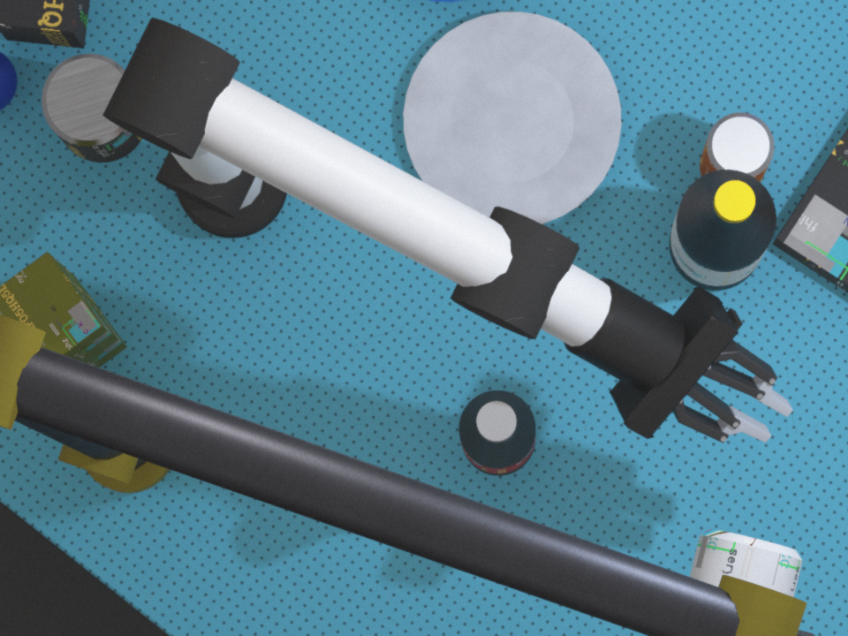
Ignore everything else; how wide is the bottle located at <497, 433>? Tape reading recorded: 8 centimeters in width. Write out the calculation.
Real size = 8.0 cm (from the question)
No estimate is needed, so the answer is 8.0 cm.
